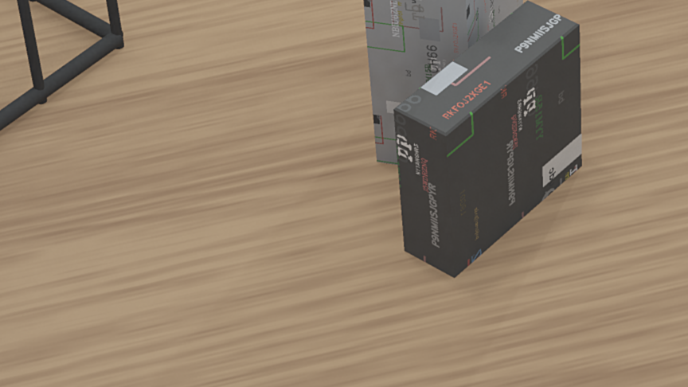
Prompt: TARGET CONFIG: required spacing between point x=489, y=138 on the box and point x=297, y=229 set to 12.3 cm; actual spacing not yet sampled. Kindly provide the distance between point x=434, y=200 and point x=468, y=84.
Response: That's roughly 4.8 cm.

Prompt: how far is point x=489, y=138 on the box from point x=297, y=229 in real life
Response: Around 10 cm.

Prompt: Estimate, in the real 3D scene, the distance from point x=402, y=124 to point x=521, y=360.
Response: Just about 10.3 cm.

